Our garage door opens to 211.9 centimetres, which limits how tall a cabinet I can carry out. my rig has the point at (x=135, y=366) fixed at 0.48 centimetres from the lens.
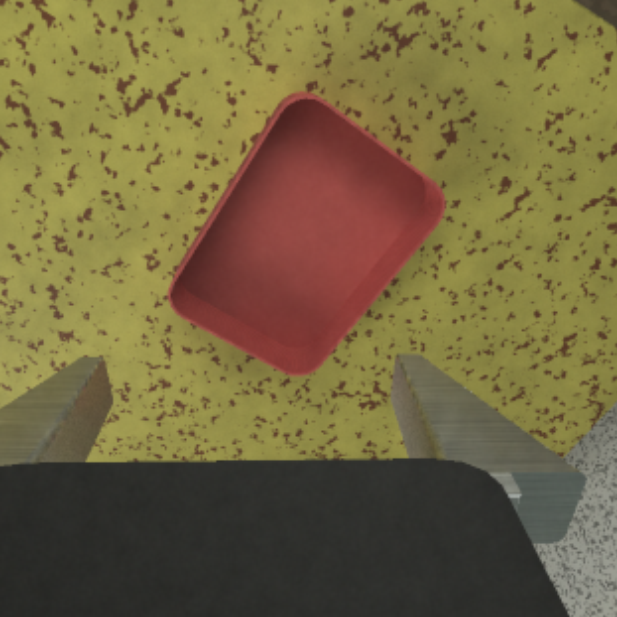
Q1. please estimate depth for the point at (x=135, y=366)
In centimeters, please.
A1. 0.48 centimetres can't be right. It looks like about 41.3 centimetres.

